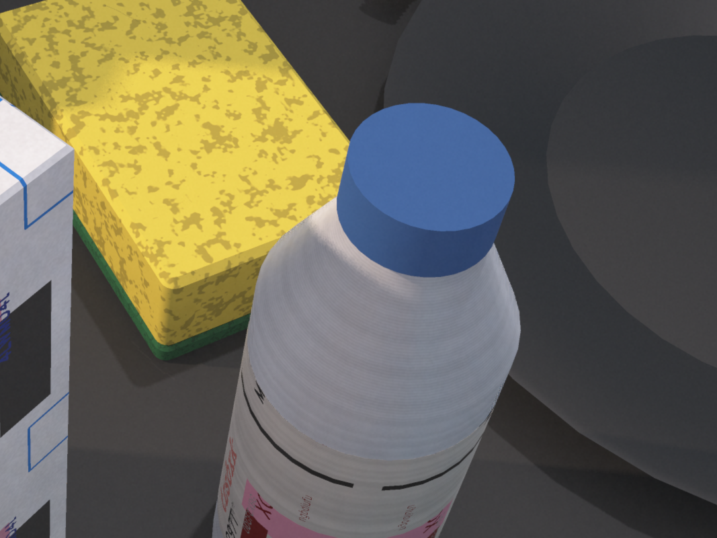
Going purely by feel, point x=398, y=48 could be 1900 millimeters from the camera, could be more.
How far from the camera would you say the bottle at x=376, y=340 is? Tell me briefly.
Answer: 277 millimeters, roughly.
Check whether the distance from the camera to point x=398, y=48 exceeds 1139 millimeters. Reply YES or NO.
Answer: NO.
